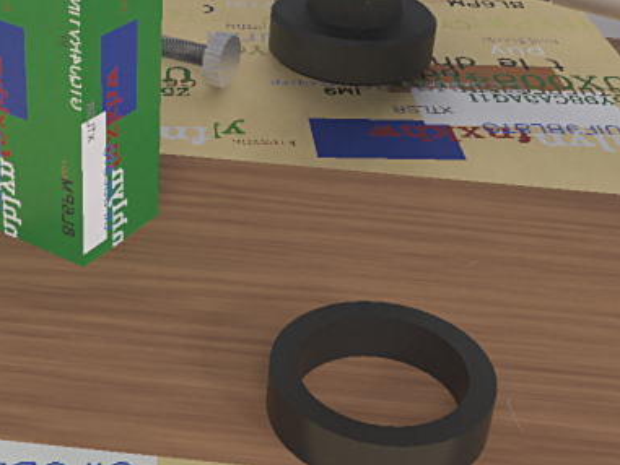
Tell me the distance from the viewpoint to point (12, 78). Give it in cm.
It's roughly 56.9 centimetres from the lens.
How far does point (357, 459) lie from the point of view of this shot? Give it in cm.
Somewhere near 48.1 centimetres.
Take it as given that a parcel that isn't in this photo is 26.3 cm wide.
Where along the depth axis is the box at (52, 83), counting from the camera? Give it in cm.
That's 55.6 centimetres.
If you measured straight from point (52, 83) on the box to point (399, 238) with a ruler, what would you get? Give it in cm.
I get 21.5 centimetres.
